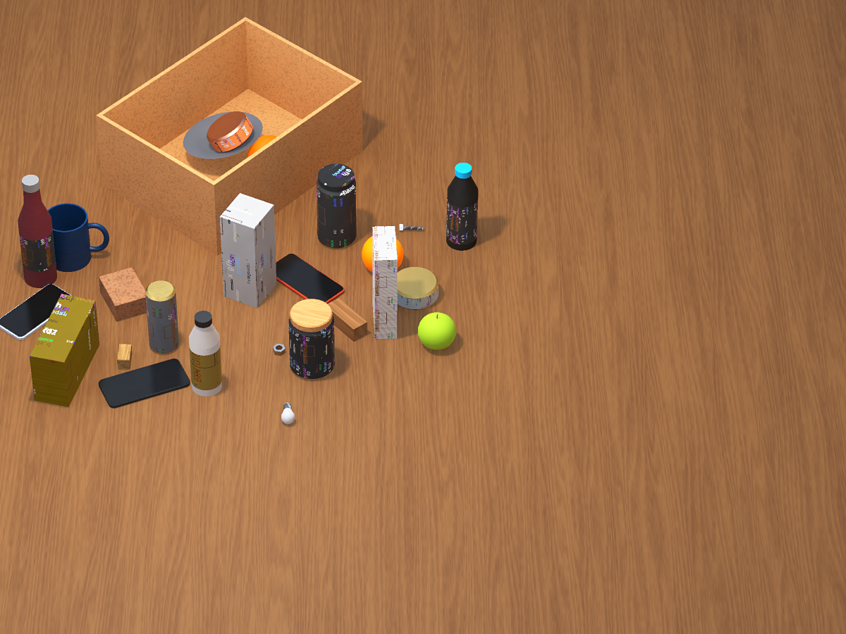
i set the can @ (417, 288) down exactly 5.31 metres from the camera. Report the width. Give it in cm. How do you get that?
Distance from the camera = 531.0 cm, as given
Opposite edges: (397, 288), (438, 288)
Size in the image = 438 - 397 = 41 px
Focal length ≈ 2900 px
Physical size = distance from the camera · size in the image / focal length = 531.0 · 41 / 2900 = 7.5 cm
